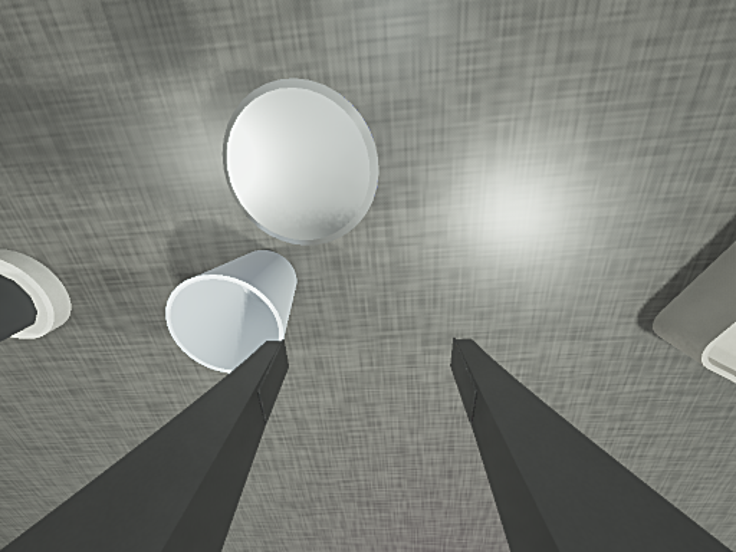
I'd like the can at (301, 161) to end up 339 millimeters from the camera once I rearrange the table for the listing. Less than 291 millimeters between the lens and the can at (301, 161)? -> yes
